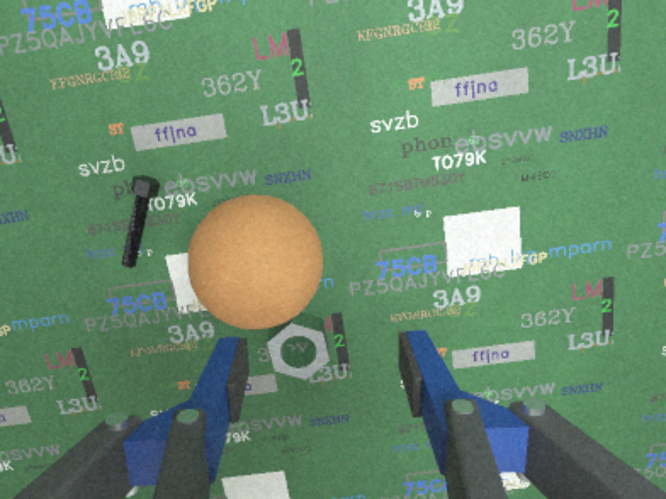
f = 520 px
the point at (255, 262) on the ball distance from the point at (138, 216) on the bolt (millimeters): 88
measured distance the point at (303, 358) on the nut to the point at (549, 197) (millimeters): 166
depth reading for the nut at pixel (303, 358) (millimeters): 306
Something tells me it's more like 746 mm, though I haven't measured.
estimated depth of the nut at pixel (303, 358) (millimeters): 306
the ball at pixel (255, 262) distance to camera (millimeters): 224
